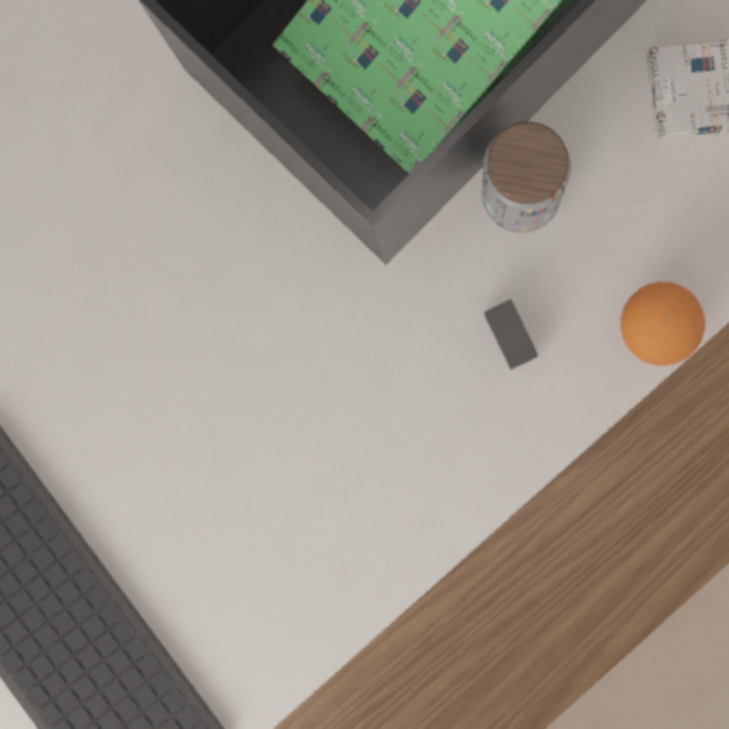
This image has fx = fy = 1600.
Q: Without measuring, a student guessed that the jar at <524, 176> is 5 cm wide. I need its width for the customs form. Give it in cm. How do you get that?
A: Distance from the camera ≈ 131.5 cm
Endpoints: (483, 165), (564, 188)
Size in pixels = sqrt((564 - 483)^2 + (188 - 165)^2) = 84 px
Actual size = distance from the camera * size in pixels / focal length = 131.5 * 84 / 1600 = 6.9 cm
